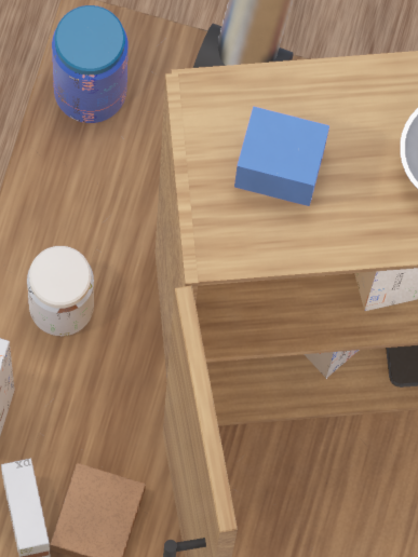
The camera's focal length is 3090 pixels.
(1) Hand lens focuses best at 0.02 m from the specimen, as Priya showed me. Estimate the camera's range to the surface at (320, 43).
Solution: It's about 4.05 m away.
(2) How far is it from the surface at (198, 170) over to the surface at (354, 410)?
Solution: About 0.52 m apart.
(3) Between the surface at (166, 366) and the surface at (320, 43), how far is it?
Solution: About 1.2 m apart.
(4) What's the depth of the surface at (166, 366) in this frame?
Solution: Roughly 2.93 m.
